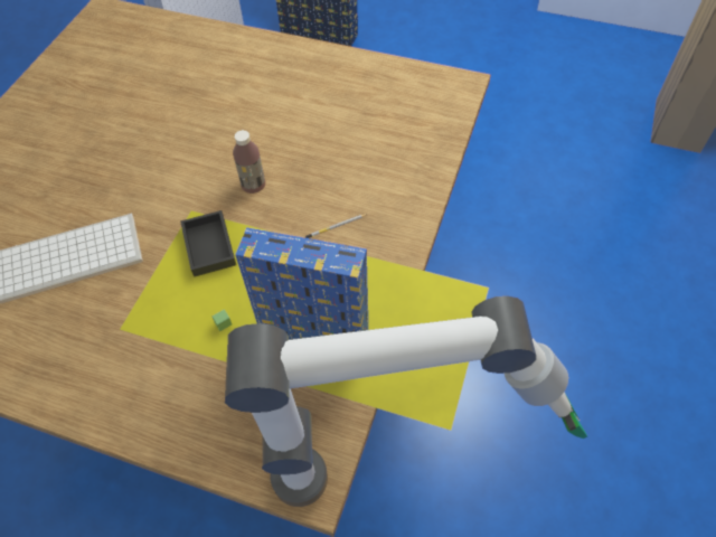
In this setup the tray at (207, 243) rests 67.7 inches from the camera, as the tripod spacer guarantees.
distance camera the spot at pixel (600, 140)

117.7 inches

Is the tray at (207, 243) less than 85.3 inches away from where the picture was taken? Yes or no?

Yes

